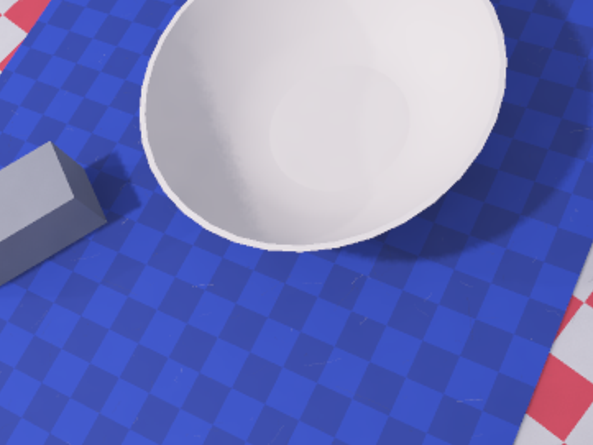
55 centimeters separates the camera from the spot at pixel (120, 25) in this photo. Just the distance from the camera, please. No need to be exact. It's 55 centimeters away.
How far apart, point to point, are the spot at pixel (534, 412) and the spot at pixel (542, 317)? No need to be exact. Straight line: 5 centimeters.
